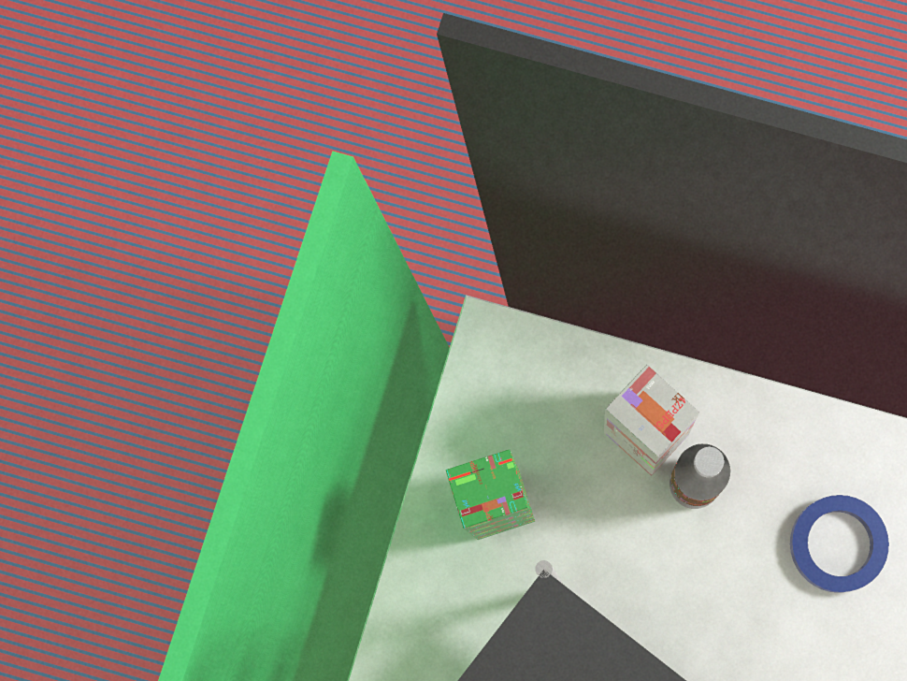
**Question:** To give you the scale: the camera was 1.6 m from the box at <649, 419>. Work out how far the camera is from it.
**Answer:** 1.6 m from the camera.

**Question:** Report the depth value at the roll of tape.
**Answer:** The camera is 1.75 m from the roll of tape.

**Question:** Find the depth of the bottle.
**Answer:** The camera is 1.58 m from the bottle.

